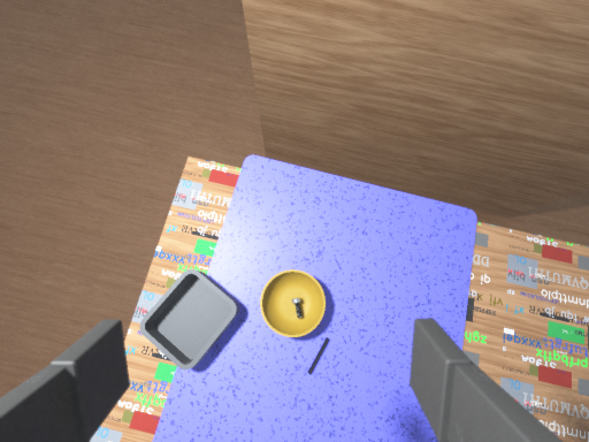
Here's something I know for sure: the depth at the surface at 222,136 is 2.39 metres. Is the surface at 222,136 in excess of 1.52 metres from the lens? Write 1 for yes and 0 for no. 1
